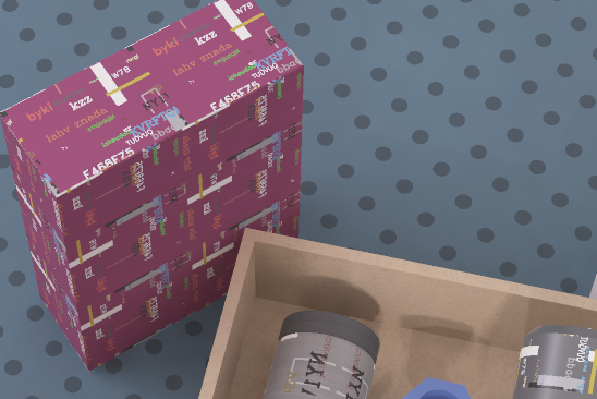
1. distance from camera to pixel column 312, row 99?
129.7 centimetres
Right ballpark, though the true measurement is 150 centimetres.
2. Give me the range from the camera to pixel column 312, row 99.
150 centimetres
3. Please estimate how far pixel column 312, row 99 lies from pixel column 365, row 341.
24.5 centimetres
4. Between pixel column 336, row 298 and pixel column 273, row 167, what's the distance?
13 centimetres
